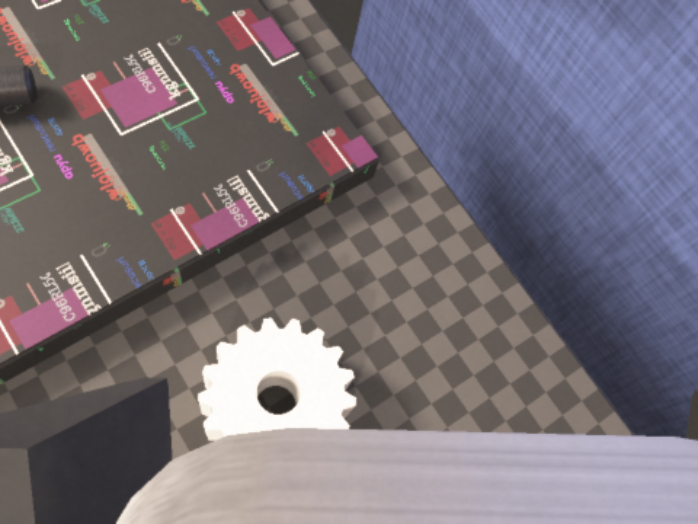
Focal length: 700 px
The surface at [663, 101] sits 31.8 cm from the camera.
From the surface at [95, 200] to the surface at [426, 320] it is 10.7 cm.
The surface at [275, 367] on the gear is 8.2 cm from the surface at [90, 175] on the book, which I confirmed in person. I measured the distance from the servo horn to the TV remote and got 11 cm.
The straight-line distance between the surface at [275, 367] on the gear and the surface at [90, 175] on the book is 8.2 cm.
